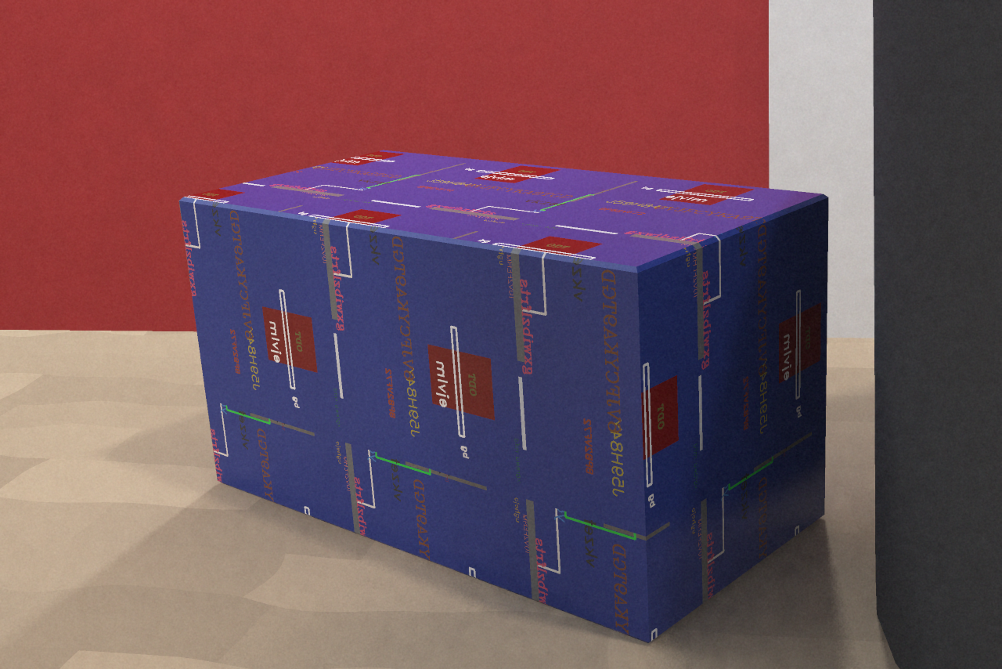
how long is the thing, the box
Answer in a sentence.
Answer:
The longest visible dimension of the box is 5.7 inches.
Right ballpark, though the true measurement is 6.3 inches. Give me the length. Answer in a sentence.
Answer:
Along its longest axis, the box measures 6.3 inches.
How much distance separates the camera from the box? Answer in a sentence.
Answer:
The camera is separated from the box by 10.8 inches.
